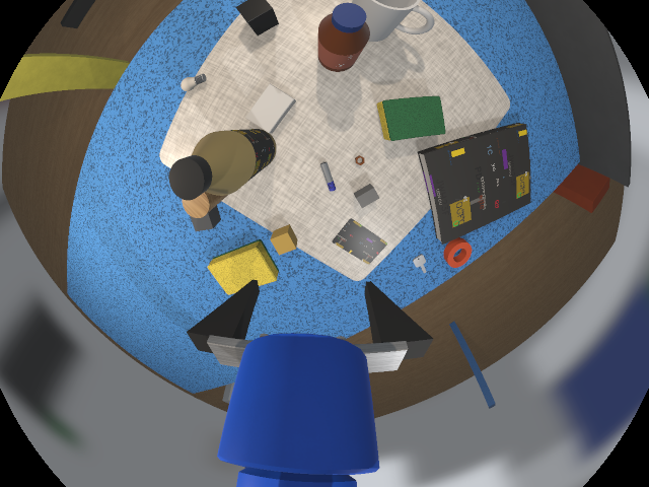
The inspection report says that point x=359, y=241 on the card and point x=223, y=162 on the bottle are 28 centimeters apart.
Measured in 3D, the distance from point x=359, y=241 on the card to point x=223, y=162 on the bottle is 28 centimeters.
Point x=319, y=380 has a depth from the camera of 7 centimeters.
